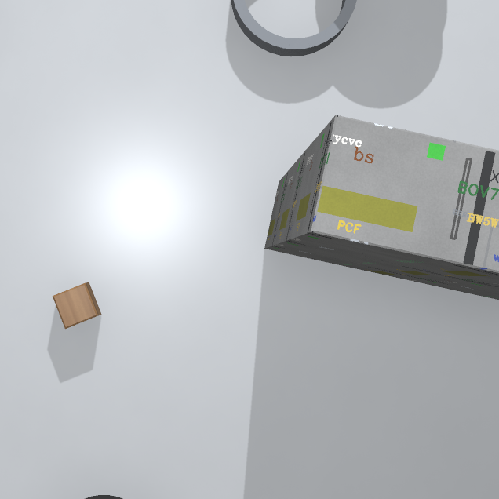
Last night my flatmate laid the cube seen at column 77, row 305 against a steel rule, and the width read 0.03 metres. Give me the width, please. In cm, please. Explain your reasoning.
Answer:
True span = 3.0 cm, as given
There's nothing to calculate: the width is 3.0 cm.
